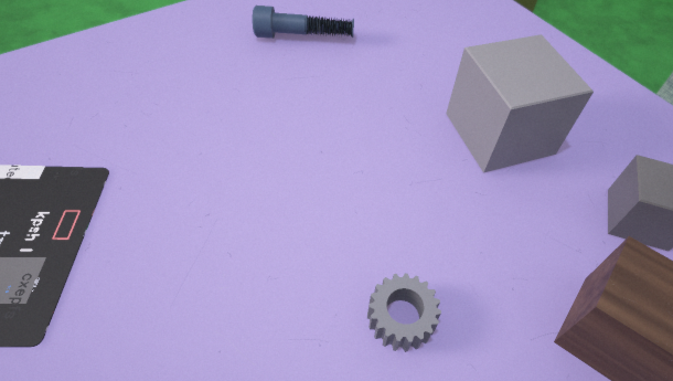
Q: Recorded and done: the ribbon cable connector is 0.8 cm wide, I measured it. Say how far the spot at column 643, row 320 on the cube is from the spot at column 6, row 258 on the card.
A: 24.7 cm or so.
